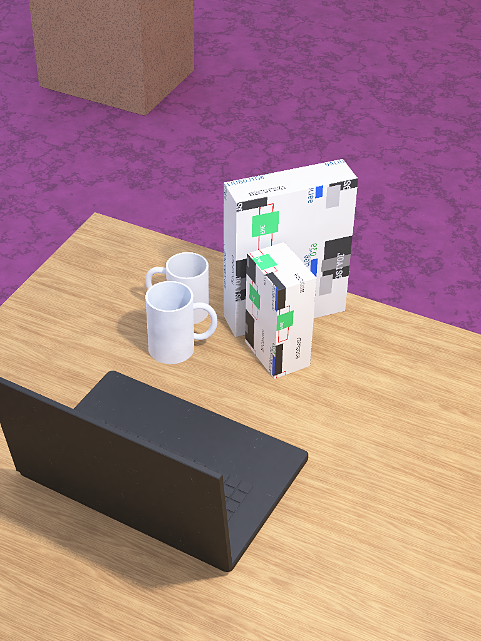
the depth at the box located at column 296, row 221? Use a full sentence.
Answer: The z-distance from the camera to the box located at column 296, row 221 is 5.6 ft.
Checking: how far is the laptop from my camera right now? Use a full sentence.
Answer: The distance between the lens and the laptop is 4.5 ft.
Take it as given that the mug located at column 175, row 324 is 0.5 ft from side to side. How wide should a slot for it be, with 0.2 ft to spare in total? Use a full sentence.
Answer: That would be 0.7 ft.
